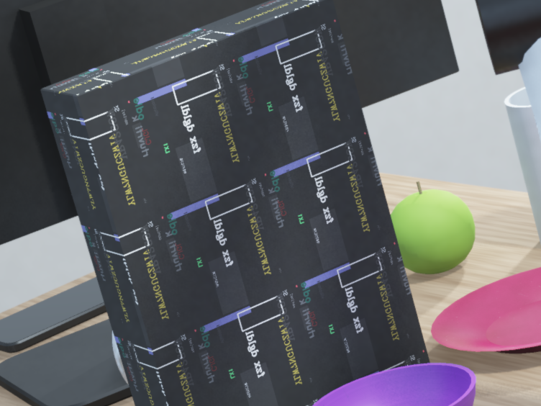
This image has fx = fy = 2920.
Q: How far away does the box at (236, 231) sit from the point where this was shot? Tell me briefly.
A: Looks like 6.2 feet.
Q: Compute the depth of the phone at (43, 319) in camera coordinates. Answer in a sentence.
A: The depth is 7.6 feet.
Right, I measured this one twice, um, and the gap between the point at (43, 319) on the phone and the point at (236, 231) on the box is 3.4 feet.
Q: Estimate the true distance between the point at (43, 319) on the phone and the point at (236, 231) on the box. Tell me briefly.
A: Straight line: 3.4 feet.
